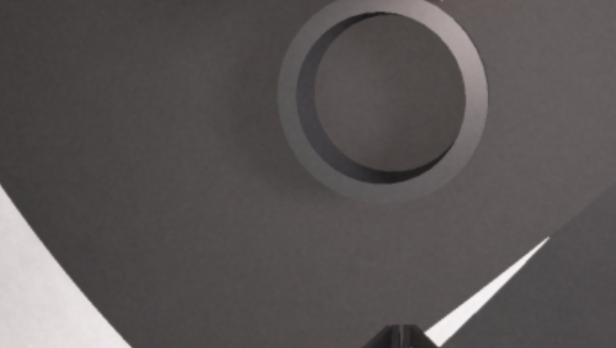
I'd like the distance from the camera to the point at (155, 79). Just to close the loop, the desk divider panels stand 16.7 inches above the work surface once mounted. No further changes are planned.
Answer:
11.4 inches
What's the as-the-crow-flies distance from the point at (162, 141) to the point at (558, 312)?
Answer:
31.9 inches
